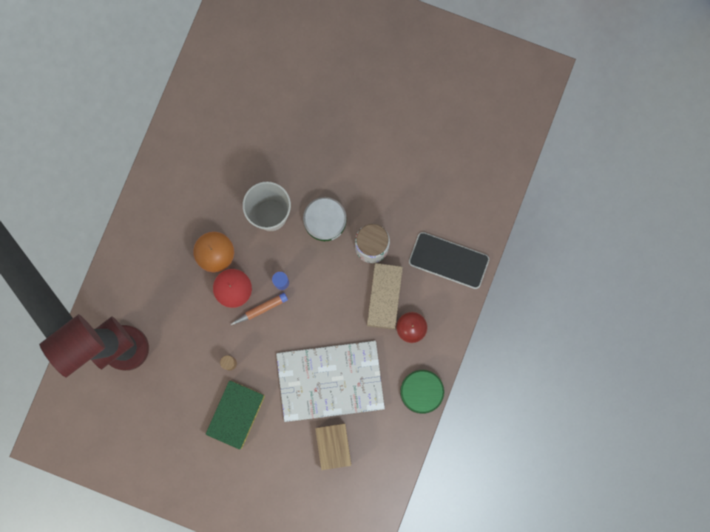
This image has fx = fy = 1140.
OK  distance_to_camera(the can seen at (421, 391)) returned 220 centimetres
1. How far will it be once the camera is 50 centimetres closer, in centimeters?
170
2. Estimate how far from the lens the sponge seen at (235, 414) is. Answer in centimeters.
220
